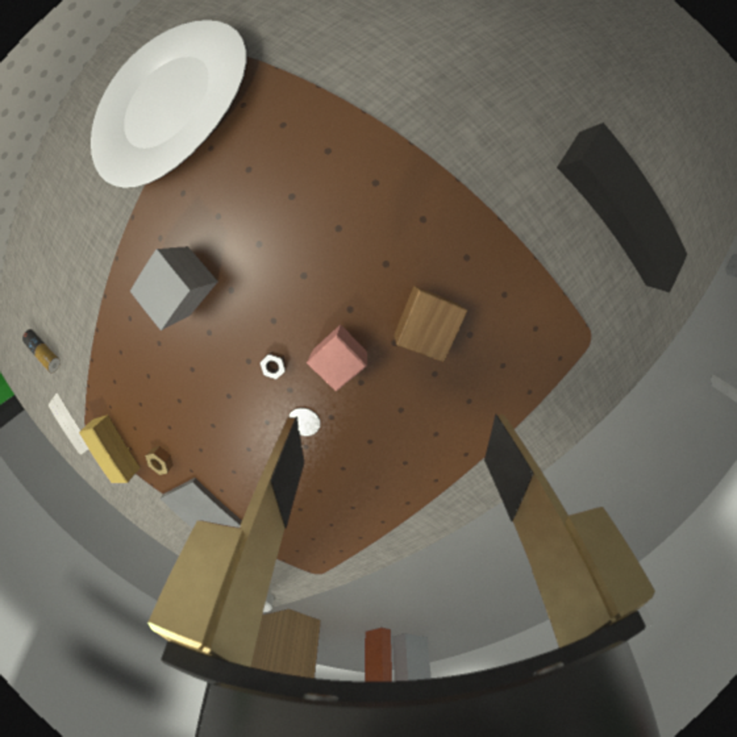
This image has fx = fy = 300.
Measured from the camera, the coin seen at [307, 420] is 0.226 m away.
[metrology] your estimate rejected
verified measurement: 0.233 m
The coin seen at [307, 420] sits 0.233 m from the camera.
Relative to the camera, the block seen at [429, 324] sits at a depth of 0.18 m.
